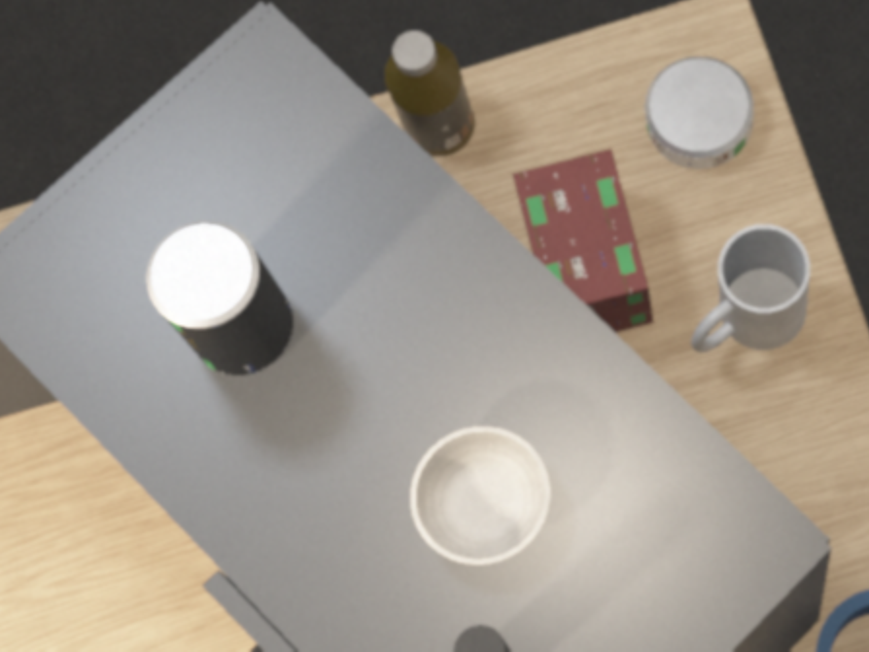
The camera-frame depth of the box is 1.75 m.
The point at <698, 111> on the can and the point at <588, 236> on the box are 0.16 m apart.
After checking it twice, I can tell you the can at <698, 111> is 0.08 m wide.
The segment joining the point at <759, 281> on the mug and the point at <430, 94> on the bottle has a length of 0.28 m.
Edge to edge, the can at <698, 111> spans 0.08 m.
